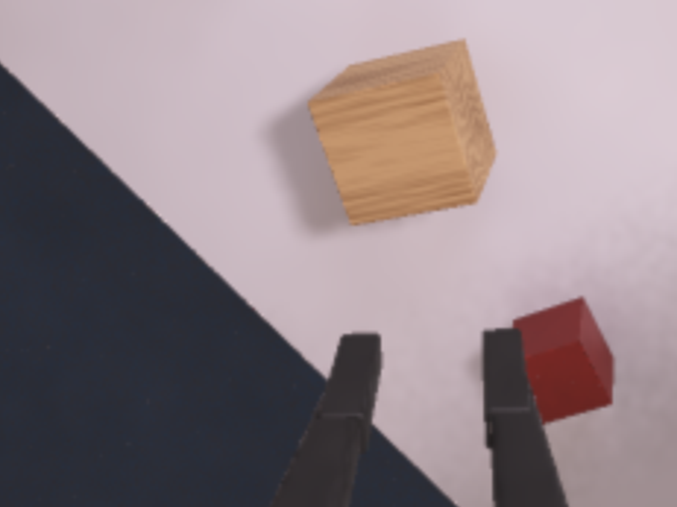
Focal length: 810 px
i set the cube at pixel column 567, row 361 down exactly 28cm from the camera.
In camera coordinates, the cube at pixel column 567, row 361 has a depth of 28cm.
